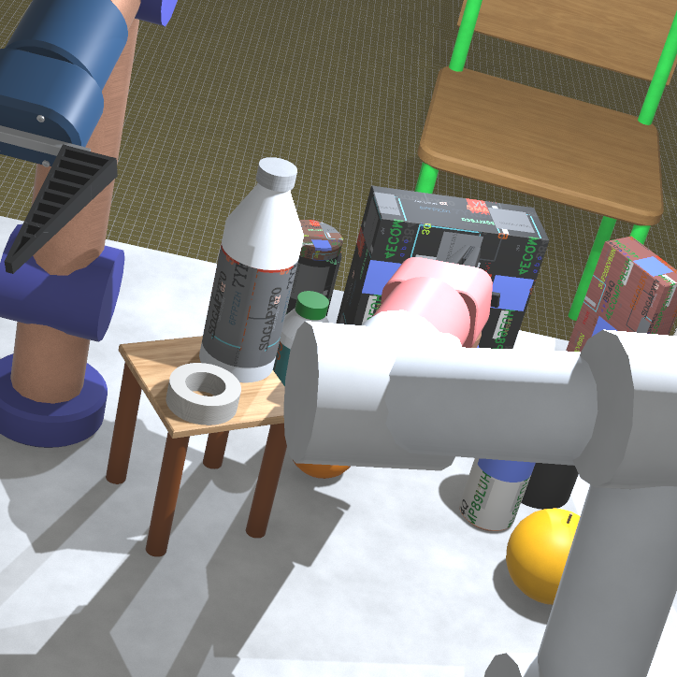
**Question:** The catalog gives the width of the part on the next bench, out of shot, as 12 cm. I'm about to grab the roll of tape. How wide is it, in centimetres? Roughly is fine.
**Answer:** Around 5 cm

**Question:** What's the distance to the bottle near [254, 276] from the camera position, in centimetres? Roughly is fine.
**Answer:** Around 116 cm

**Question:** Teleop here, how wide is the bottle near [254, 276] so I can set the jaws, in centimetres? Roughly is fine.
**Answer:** Around 6 cm

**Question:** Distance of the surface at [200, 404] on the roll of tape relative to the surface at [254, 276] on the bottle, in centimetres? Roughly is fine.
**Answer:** Around 11 cm

